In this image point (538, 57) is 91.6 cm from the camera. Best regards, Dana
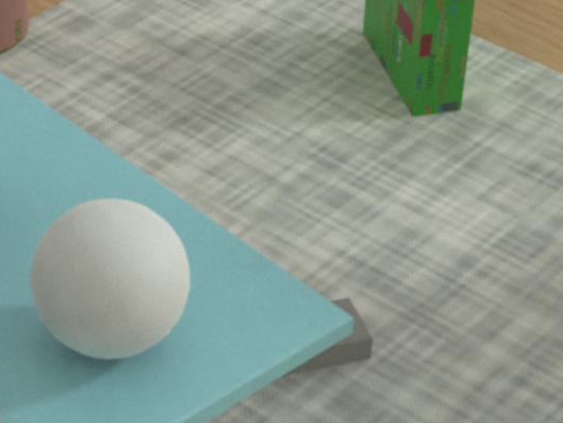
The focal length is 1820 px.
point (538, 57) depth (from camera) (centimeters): 91.6
